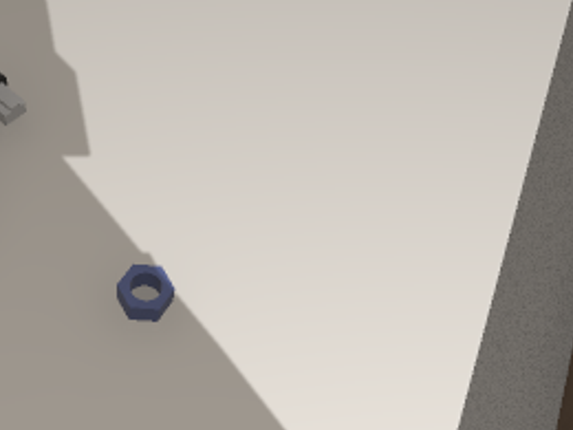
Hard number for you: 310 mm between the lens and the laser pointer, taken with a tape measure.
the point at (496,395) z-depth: 1055 mm
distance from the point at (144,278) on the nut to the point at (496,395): 792 mm
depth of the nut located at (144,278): 347 mm
